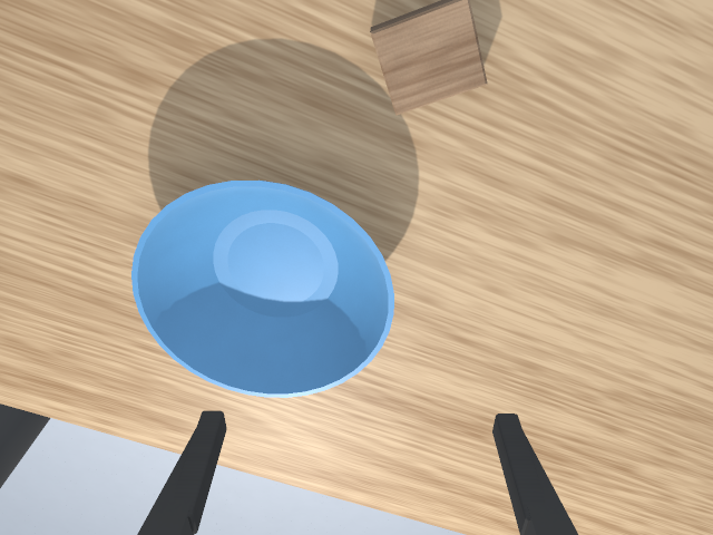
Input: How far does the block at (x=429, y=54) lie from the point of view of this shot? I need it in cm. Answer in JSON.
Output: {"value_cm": 21.6}
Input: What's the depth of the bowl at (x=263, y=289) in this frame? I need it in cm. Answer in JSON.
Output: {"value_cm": 30.2}
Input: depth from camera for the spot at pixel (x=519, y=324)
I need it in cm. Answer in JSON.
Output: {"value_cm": 31.3}
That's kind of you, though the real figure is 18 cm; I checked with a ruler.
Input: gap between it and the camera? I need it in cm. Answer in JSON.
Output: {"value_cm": 18}
